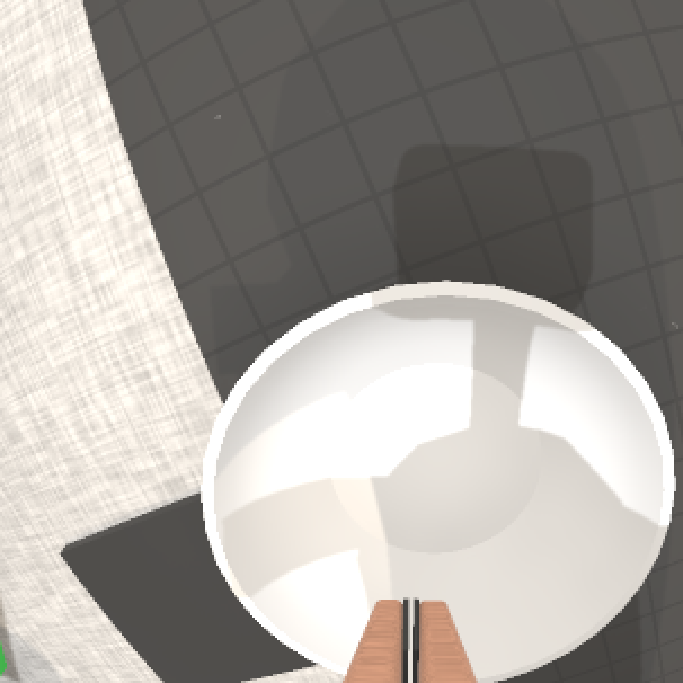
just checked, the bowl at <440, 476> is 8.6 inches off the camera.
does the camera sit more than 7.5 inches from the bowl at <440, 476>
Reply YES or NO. YES
